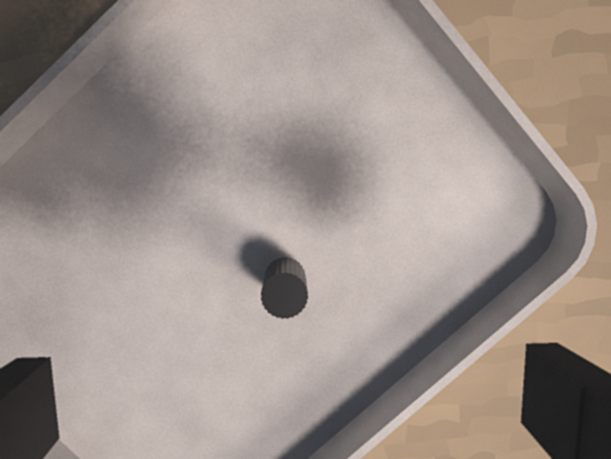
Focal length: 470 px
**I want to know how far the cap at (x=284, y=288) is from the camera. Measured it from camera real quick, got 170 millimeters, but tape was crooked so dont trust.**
169 millimeters

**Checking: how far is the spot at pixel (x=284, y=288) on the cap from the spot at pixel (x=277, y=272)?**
7 millimeters

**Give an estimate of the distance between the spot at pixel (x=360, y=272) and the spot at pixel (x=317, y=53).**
91 millimeters

